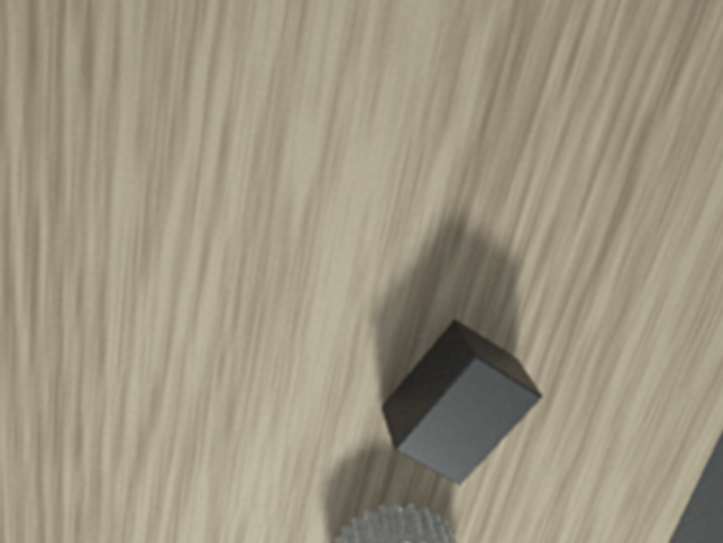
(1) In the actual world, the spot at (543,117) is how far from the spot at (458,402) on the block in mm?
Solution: 86 mm.
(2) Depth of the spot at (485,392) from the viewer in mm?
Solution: 242 mm.
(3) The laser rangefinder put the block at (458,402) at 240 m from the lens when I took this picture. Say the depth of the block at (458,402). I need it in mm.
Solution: 240 m can't be right. It looks like about 242 mm.
